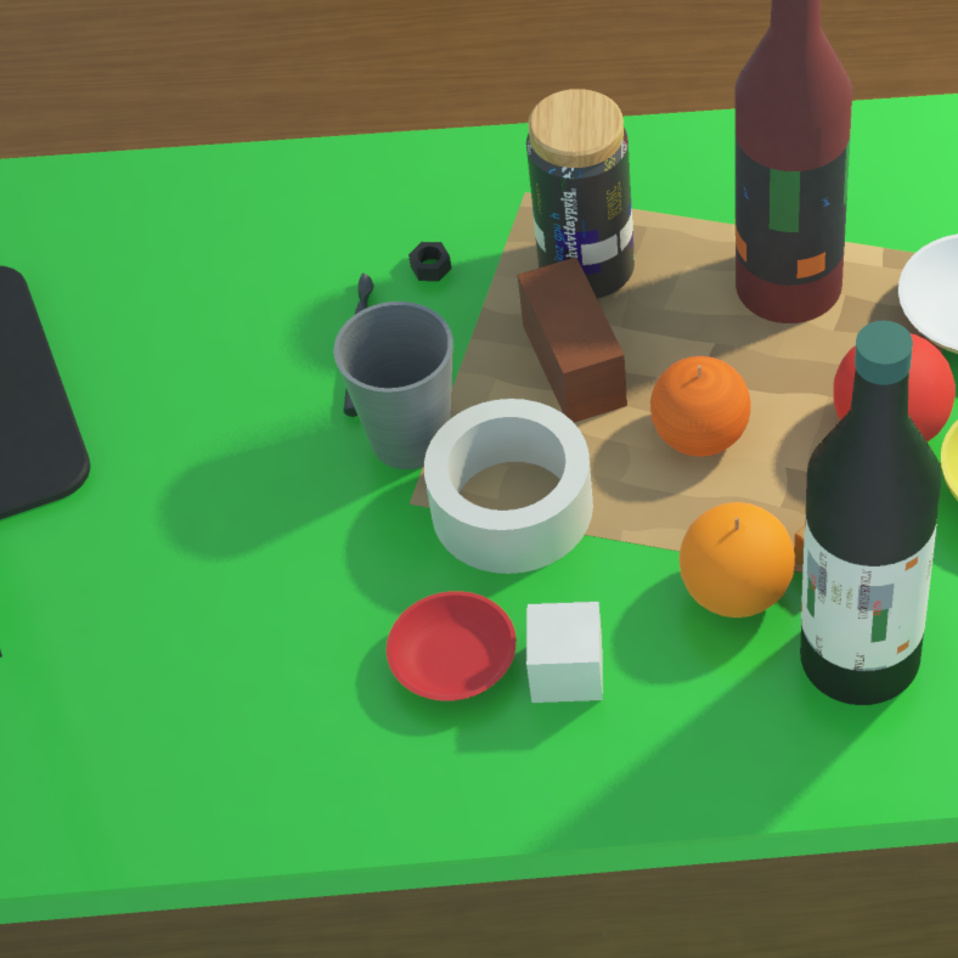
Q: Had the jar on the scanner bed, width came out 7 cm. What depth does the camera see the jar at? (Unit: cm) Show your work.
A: Actual size = 7.0 cm (your figure)
Opposite edges: (532, 197), (630, 191)
Size in the image = √((630 - 532)² + (197 - 191)²) = 98 px
Focal length ≈ 2310 px
Depth = focal length · actual size / size in the image = 2310 · 7.0 / 98 = 165.0 cm
